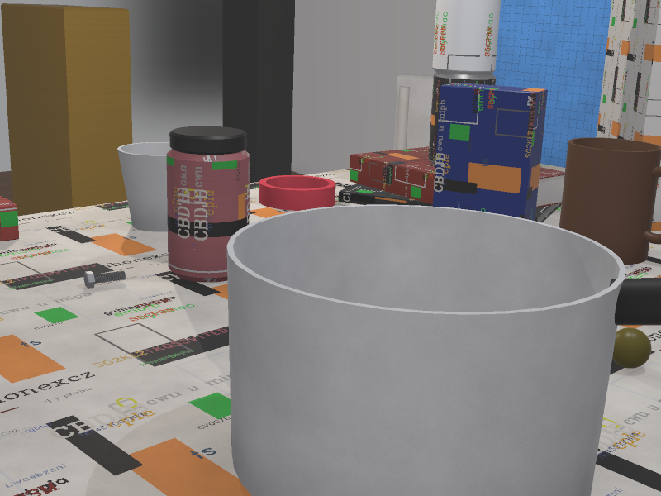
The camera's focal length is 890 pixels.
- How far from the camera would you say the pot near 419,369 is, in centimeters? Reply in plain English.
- I'd estimate 36.9 cm.
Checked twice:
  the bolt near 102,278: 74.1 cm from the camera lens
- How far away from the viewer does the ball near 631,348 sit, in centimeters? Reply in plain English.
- That's 59.7 cm.
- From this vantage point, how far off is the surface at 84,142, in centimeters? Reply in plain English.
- Depth: 187.5 cm.
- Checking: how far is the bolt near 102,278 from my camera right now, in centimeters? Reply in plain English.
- The camera is 74.1 cm from the bolt near 102,278.
